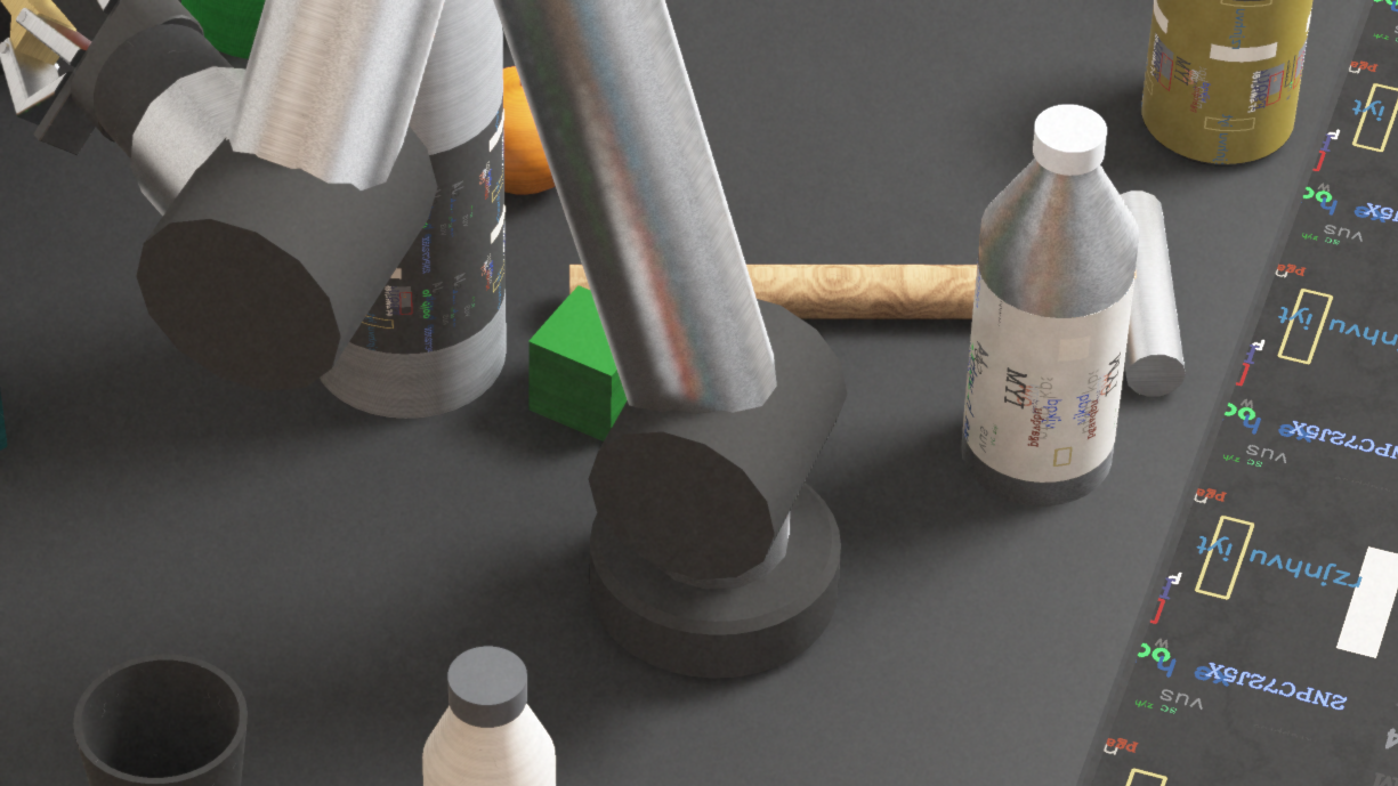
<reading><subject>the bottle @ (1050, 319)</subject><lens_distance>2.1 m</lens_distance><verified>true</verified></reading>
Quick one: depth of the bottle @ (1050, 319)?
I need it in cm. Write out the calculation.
Distance from the camera = 210.0 cm (your figure)
No estimate is needed, so the answer is 210.0 cm.
